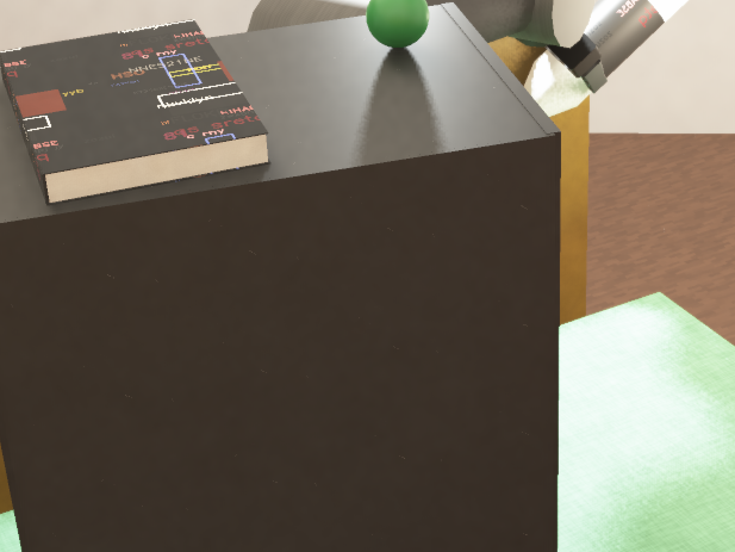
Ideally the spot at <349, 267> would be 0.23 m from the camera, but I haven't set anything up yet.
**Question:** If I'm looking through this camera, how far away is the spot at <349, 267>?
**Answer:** 1.27 m.

